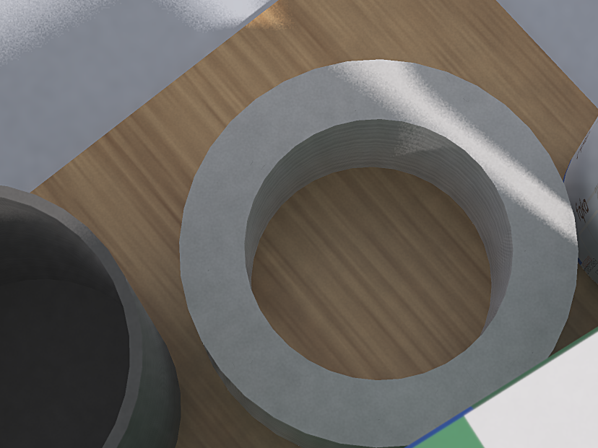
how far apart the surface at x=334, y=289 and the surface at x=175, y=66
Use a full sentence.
A straight line from the surface at x=334, y=289 to the surface at x=175, y=66 would be 0.092 m long.
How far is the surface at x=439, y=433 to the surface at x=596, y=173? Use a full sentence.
Between the surface at x=439, y=433 and the surface at x=596, y=173, the distance is 0.168 m.
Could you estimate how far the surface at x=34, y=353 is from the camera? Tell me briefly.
The depth of the surface at x=34, y=353 is 0.431 m.
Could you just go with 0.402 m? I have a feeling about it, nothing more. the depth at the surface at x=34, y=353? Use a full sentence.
The distance from the camera to the surface at x=34, y=353 is 0.431 m.
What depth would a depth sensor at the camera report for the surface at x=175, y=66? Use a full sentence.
The camera sees the surface at x=175, y=66 at a depth of 0.461 m.
